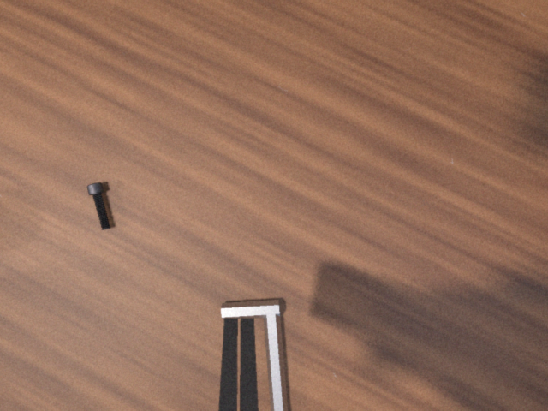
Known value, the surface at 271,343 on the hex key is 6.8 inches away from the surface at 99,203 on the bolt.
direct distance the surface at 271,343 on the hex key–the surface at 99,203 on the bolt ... 6.8 inches.
